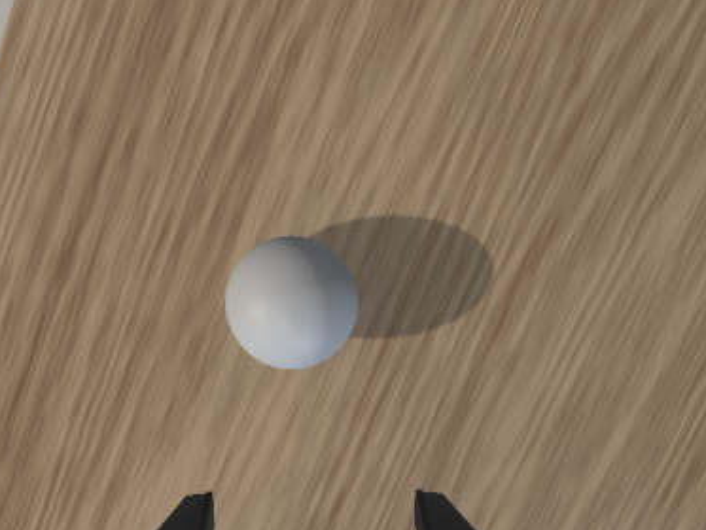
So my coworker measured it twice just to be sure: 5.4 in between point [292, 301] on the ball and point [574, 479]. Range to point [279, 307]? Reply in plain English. In camera coordinates, point [279, 307] has a depth of 10.8 in.
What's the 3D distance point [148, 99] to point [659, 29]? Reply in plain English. A string stretched from point [148, 99] to point [659, 29] would measure 6.7 in.
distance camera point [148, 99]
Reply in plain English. The camera is separated from point [148, 99] by 11.7 in.
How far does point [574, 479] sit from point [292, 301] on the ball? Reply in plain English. The segment joining point [292, 301] on the ball and point [574, 479] has a length of 5.4 in.
